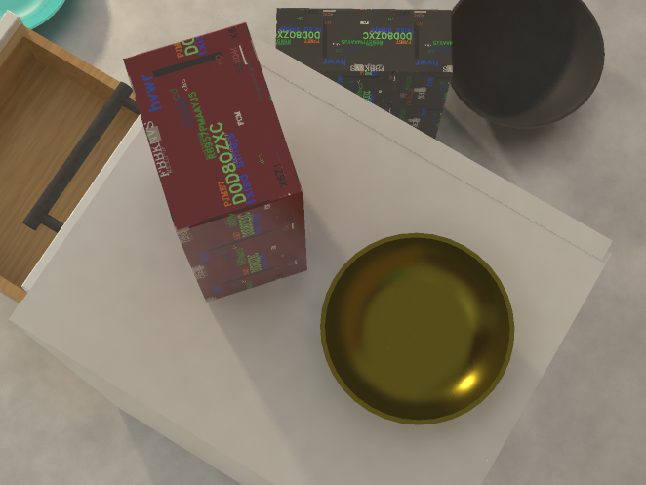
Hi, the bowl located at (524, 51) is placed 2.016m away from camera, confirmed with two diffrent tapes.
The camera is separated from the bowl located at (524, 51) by 2.016m.
